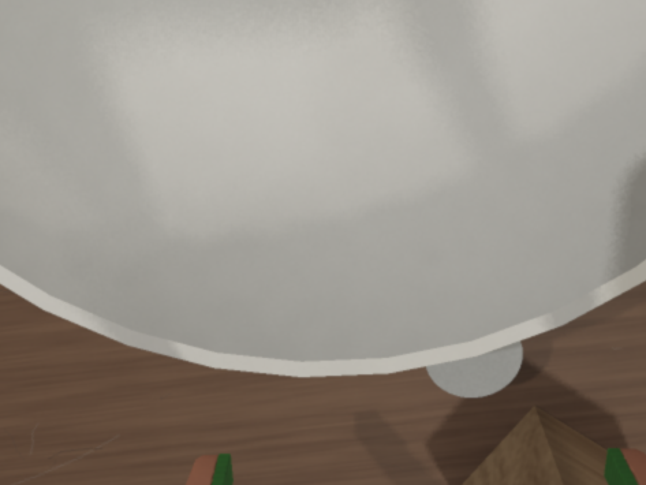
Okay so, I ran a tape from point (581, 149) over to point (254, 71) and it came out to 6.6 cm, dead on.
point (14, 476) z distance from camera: 19.8 cm.
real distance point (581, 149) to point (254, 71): 6.6 cm.
